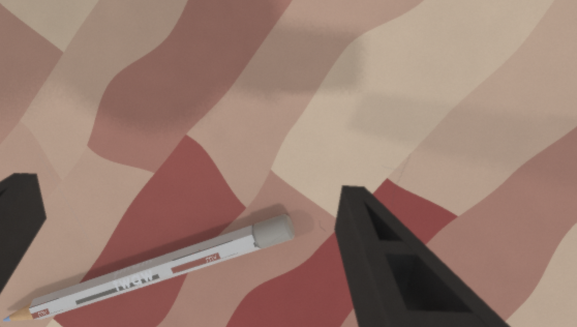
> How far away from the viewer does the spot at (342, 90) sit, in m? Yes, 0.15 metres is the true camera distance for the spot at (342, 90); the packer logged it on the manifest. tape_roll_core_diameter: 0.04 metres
0.15
